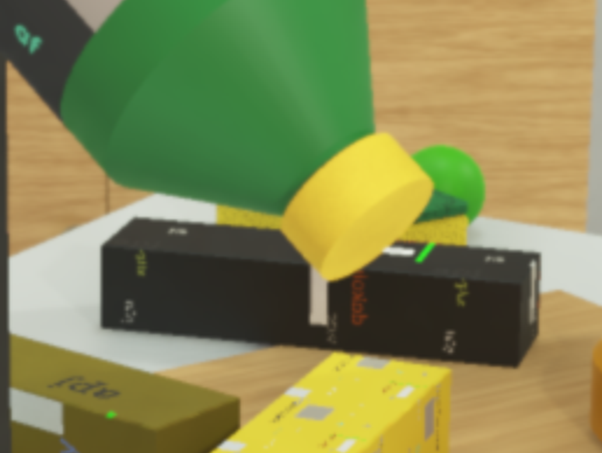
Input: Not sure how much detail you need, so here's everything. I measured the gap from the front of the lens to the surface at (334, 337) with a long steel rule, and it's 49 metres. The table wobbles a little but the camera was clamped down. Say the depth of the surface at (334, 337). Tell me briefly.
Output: About 1.304 metres, going by the photo. Is 49 metres a typo?
